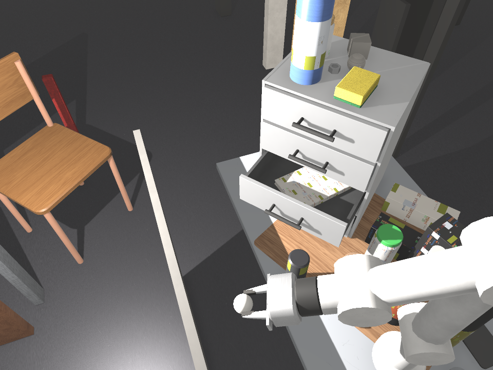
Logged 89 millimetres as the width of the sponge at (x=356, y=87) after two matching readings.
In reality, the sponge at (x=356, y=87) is 89 millimetres wide.
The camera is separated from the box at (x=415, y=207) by 1341 millimetres.
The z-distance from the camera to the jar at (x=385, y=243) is 1137 millimetres.
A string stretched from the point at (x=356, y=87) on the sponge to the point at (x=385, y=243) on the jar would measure 481 millimetres.
